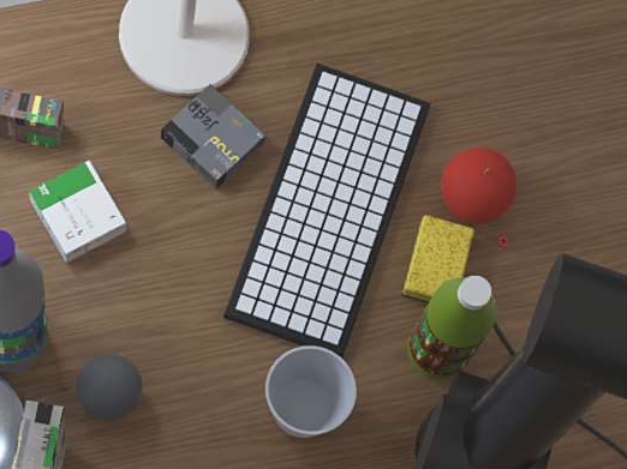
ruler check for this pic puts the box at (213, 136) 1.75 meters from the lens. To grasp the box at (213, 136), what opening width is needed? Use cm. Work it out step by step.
Distance = 175.0 cm (your figure)
Edges: (183, 108), (242, 164)
Size in pixels = √((242 - 183)² + (164 - 108)²) = 81 px
Focal length ≈ 2030 px
Actual size = distance × size in pixels / focal length = 175.0 × 81 / 2030 = 7.0 cm
